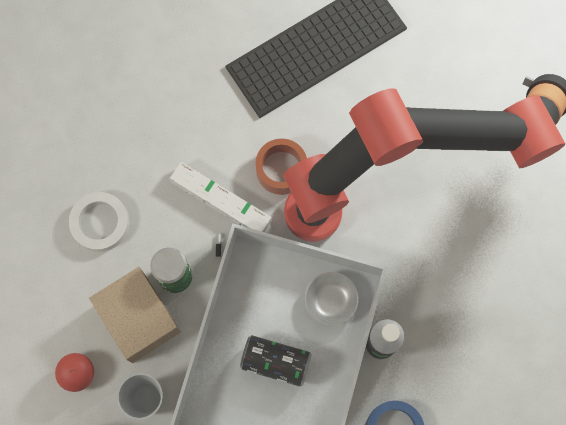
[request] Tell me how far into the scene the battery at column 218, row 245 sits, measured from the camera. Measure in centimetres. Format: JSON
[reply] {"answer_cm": 188}
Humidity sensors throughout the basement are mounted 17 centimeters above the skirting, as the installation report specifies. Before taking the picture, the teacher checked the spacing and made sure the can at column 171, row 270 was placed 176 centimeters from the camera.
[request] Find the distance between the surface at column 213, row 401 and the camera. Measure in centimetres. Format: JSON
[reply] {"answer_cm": 182}
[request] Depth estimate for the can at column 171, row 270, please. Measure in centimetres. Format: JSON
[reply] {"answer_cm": 176}
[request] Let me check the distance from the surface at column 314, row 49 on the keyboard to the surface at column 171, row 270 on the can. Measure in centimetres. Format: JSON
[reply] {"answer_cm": 55}
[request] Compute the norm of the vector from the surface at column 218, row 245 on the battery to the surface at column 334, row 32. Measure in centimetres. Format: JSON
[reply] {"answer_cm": 50}
